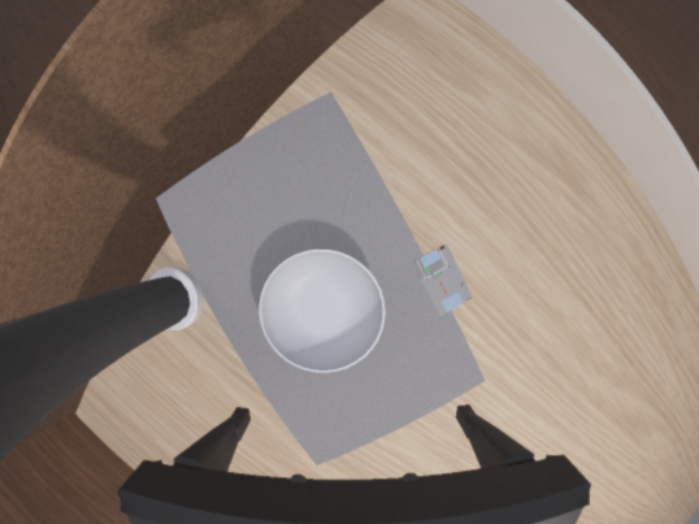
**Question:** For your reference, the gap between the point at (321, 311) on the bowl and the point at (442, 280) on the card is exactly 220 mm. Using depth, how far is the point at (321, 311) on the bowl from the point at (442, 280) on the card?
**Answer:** From what you told me, 220 mm.

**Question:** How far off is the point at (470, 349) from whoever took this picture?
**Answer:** The camera is 595 mm from the point at (470, 349).

